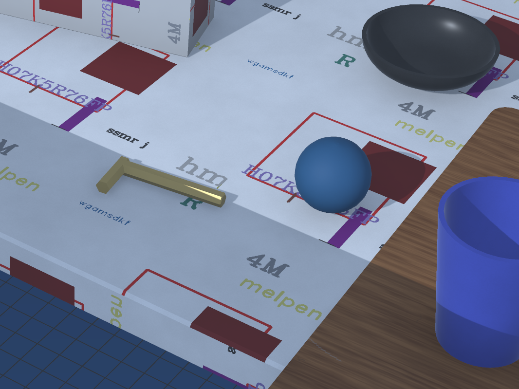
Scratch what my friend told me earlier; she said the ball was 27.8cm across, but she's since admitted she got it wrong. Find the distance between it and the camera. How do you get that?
Actual span ≈ 4.5 cm
Edges: (305, 201), (360, 147)
Span in pixels = √((360 − 305)² + (201 − 147)²) = 77 px
Focal length ≈ 1550 px
Depth = focal length × actual span / span in pixels = 1550 × 4.5 / 77 = 90.6 cm
